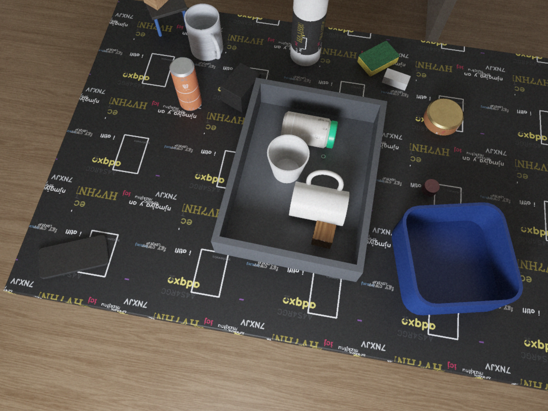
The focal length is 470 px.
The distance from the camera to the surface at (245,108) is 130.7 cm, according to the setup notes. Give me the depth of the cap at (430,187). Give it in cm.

It's 119.2 cm away.

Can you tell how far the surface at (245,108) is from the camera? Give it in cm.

According to the information above, 130.7 cm.

